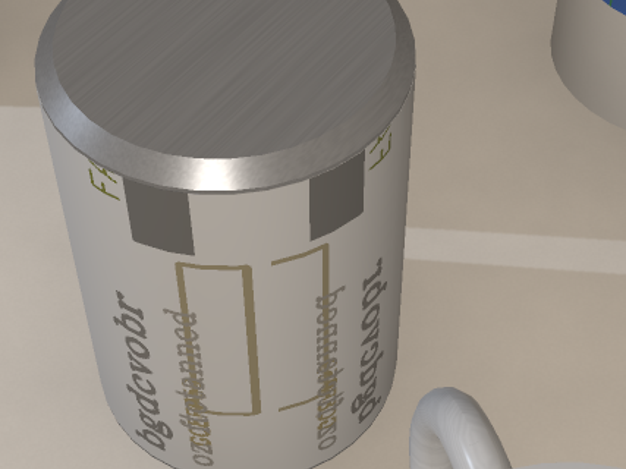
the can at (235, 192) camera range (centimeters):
25
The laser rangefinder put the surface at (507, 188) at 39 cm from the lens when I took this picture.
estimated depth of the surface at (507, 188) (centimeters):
39
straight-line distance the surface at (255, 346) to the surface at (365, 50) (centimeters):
6
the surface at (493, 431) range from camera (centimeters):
25
